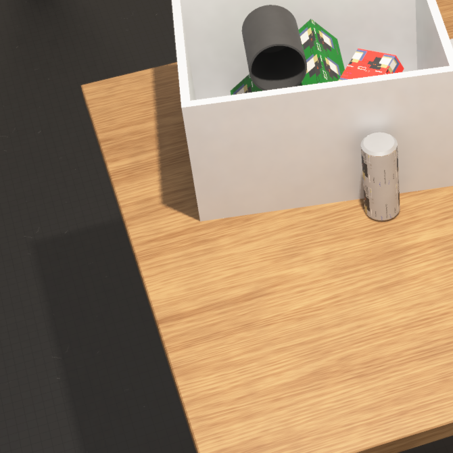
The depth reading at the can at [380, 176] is 202 cm.
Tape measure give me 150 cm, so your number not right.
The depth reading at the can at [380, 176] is 150 cm.
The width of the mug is 6 cm.
